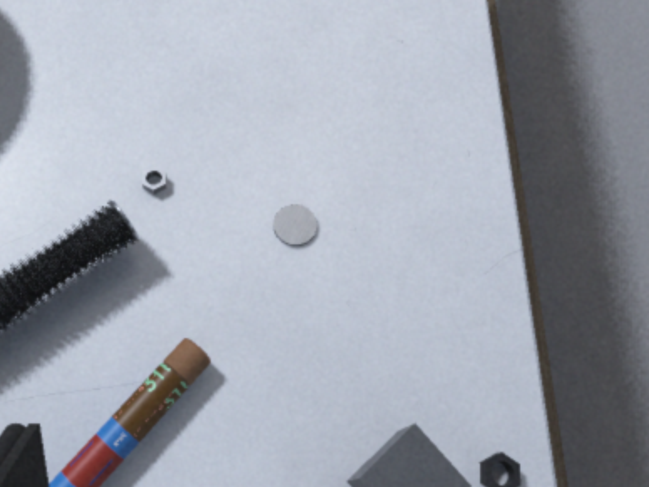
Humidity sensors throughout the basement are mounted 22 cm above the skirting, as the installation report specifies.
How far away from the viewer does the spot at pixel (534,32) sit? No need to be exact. 107 cm.
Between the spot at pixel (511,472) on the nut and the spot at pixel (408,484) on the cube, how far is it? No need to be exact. 5 cm.
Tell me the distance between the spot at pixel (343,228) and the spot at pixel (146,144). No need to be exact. 9 cm.
